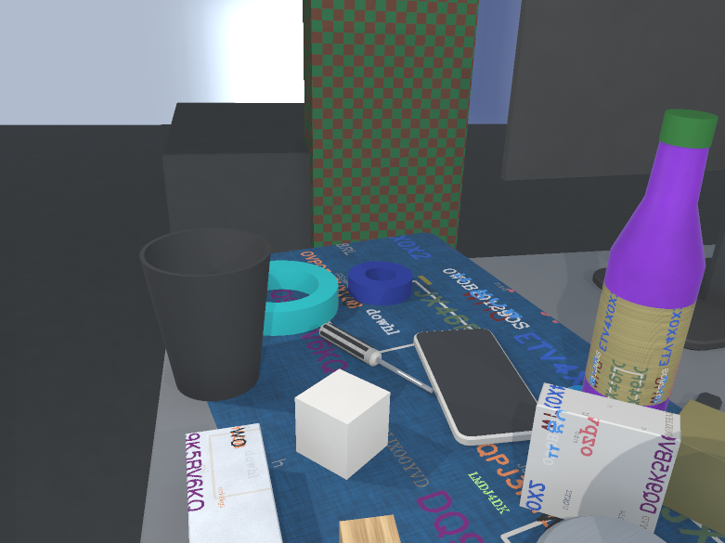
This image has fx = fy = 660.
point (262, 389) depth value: 51.8 centimetres
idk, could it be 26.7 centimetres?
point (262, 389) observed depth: 51.8 centimetres
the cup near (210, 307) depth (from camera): 45.9 centimetres
